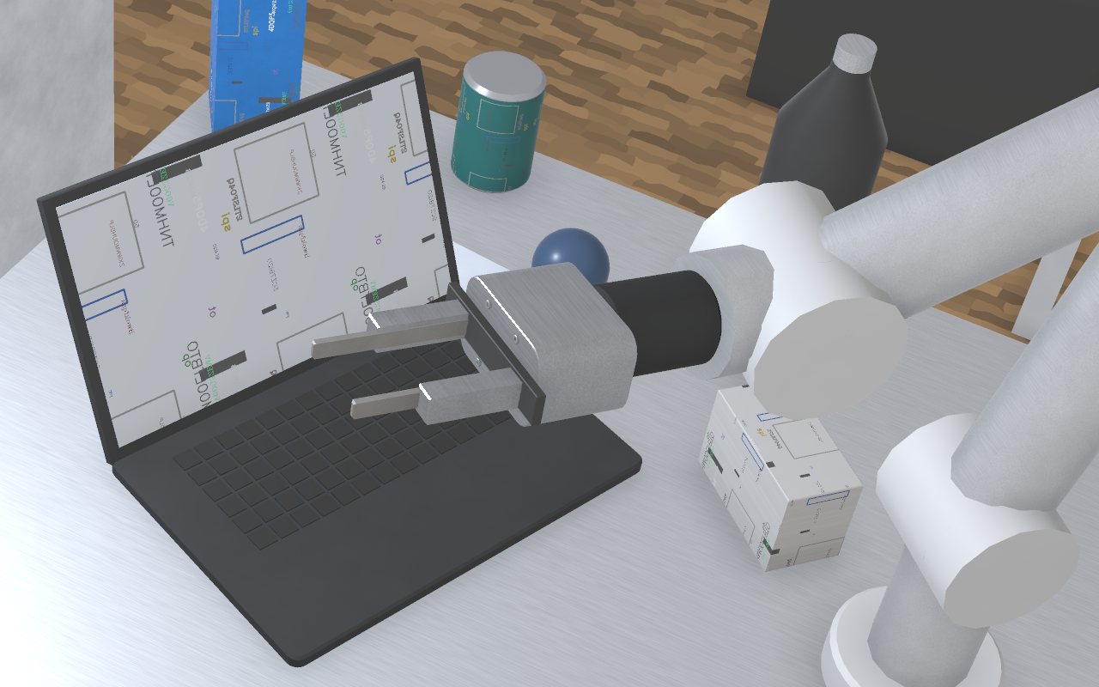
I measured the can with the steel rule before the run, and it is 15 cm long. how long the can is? The answer is 15 cm.
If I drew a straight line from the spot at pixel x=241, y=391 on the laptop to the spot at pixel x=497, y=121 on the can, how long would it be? It comes to 43 cm.
